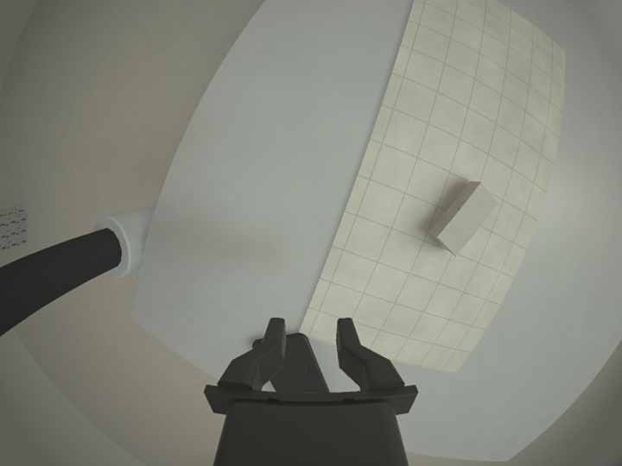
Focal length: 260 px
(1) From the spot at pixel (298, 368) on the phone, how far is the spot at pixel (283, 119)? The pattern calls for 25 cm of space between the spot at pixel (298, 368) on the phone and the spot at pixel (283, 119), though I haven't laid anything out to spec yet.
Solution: Straight line: 28.7 cm.
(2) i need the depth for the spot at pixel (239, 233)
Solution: Maybe 26.9 cm.
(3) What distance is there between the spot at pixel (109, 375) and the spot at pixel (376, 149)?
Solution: Roughly 255 cm in a straight line.
